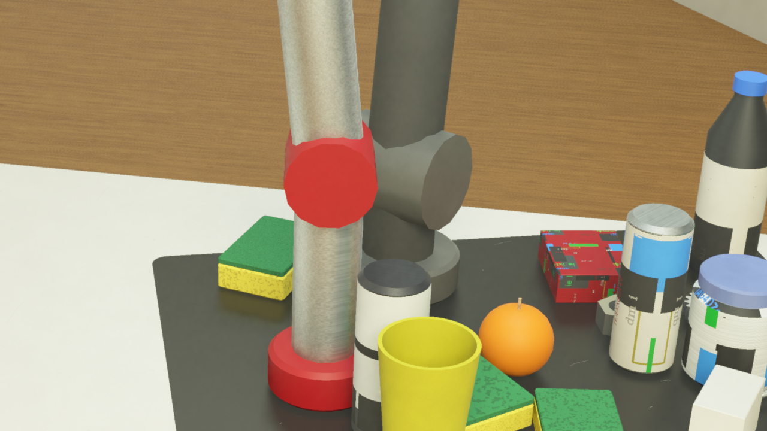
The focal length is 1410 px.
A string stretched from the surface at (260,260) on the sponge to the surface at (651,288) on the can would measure 34 centimeters.
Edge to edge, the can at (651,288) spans 5 centimeters.
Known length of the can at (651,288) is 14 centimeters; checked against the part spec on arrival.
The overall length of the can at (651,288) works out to 14 centimeters.
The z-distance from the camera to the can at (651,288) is 111 centimeters.
